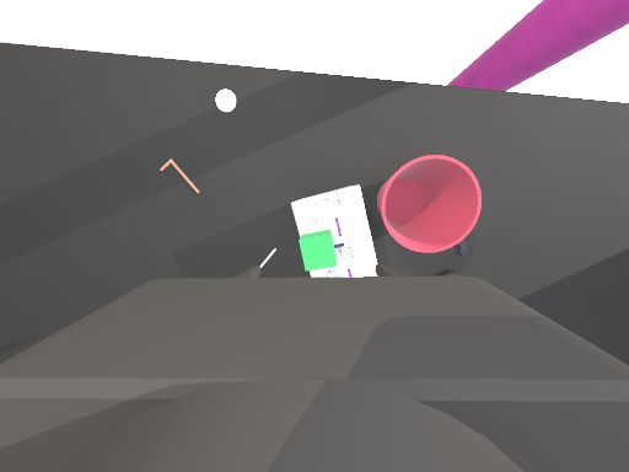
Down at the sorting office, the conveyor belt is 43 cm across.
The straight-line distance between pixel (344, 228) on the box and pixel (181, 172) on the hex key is 23 cm.
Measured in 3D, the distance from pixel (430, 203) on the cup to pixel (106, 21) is 125 cm.
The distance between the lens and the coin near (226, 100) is 31 cm.
